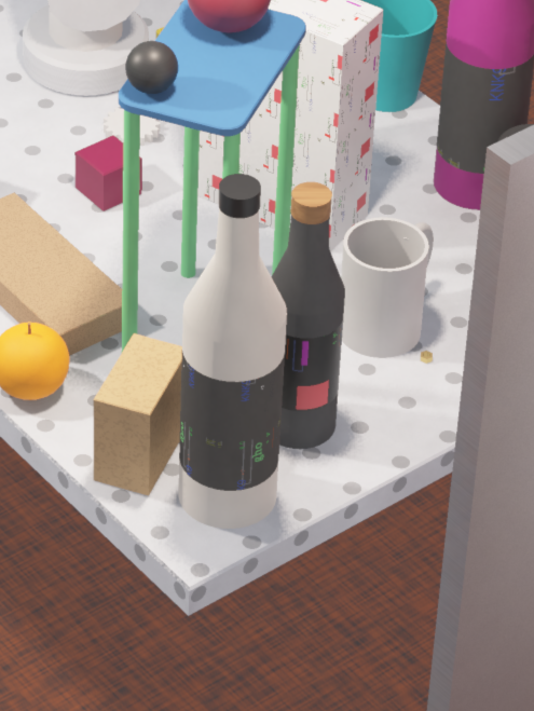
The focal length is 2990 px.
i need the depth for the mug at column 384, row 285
Around 2.39 meters
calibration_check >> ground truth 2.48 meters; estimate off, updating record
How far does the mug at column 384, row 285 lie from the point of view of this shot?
2.48 meters
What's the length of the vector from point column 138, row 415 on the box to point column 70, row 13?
Around 0.54 meters
